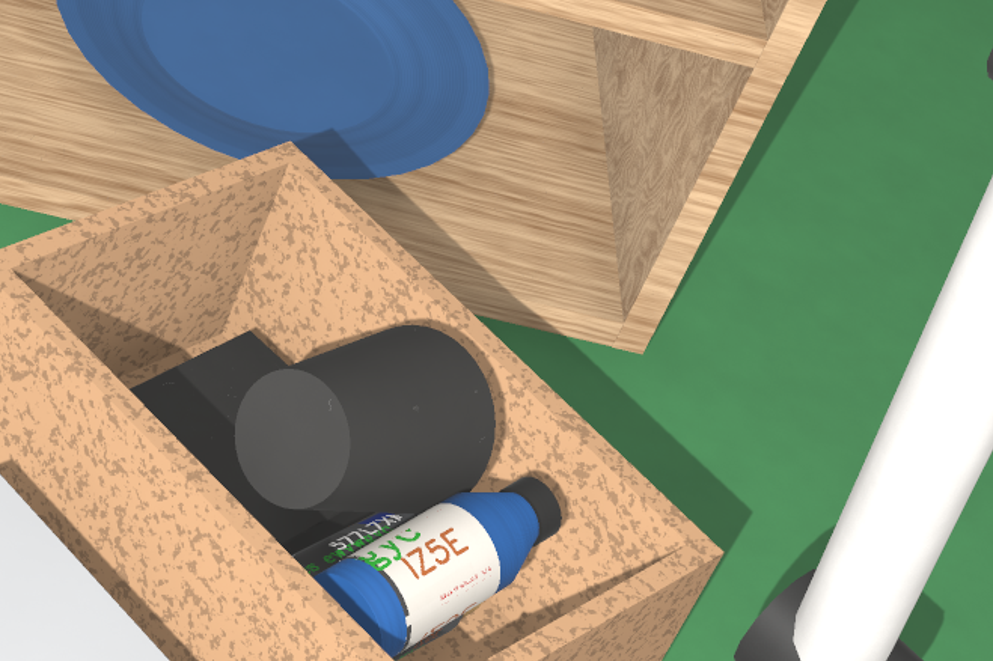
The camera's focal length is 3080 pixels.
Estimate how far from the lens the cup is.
Approximately 1.3 meters.
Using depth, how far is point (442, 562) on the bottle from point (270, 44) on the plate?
Approximately 0.5 meters.
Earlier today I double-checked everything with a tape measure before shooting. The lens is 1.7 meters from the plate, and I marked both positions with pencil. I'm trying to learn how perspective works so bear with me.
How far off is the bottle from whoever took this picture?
Approximately 1.3 meters.
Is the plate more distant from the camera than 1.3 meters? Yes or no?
Yes.
